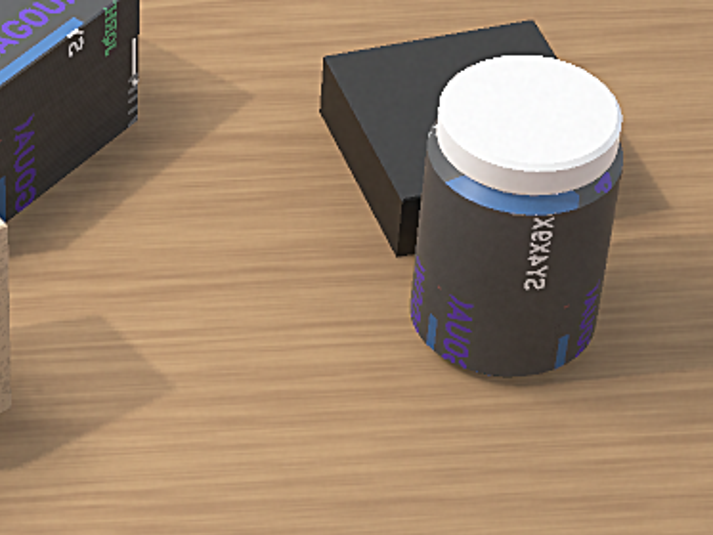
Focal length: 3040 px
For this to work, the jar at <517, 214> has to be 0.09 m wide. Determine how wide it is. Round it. That'd be about 0.07 m.
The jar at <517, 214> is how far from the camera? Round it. 1.1 m or so.
